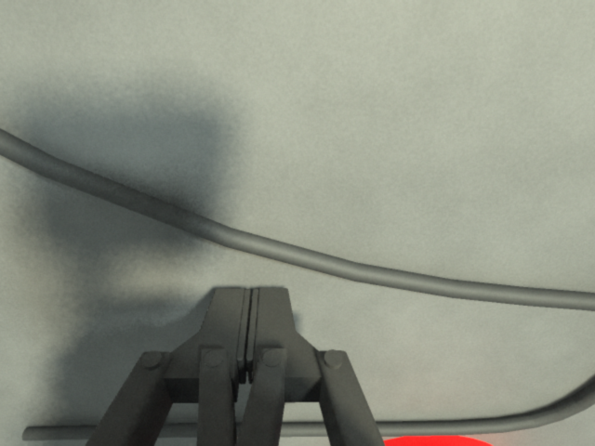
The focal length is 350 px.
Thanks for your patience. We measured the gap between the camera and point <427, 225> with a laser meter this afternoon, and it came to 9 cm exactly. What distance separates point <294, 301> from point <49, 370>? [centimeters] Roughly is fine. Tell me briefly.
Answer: The Euclidean distance from point <294, 301> to point <49, 370> measures 9 cm.
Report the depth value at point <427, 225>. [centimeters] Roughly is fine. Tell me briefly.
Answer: The distance between the lens and point <427, 225> is 9 cm.
